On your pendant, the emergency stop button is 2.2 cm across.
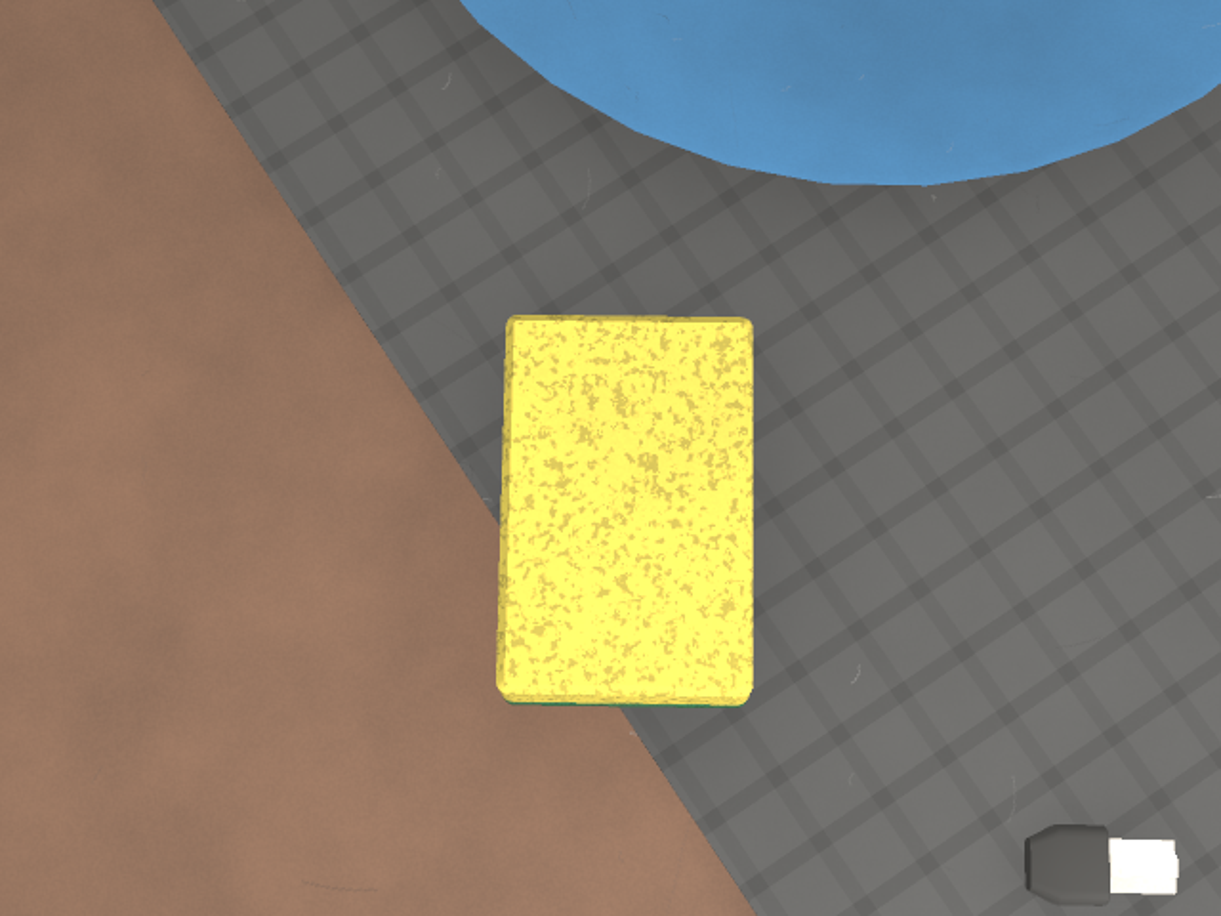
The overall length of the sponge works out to 8.8 cm.
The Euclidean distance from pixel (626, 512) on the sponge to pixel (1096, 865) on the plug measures 13 cm.
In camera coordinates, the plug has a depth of 45.3 cm.
